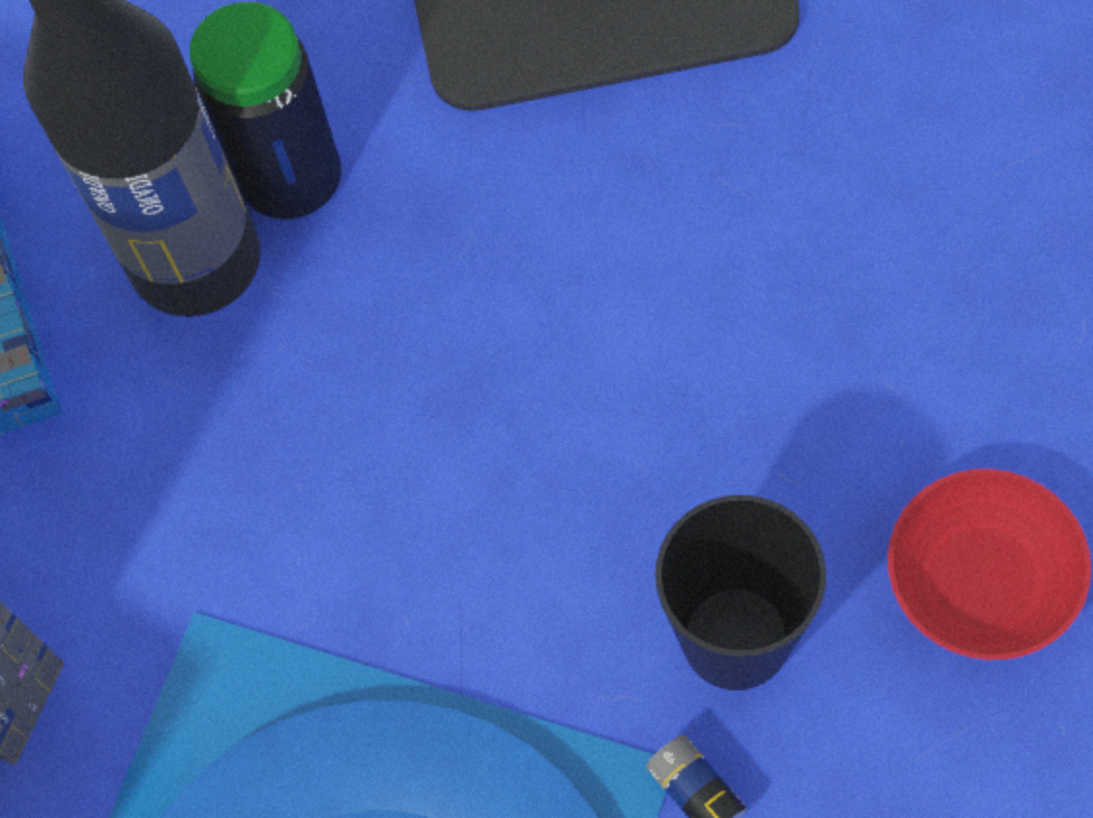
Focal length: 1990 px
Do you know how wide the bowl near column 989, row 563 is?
Around 10.4cm, I'd say.

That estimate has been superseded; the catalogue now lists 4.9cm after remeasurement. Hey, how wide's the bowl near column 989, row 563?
That's given as 4.9cm.

